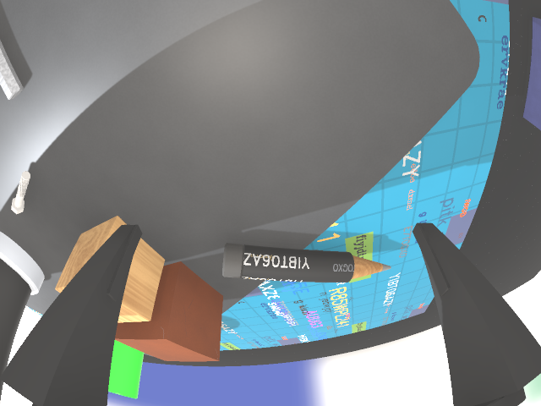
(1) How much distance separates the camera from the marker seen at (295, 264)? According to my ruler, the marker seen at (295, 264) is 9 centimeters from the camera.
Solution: The distance between the lens and the marker seen at (295, 264) is 9 centimeters.
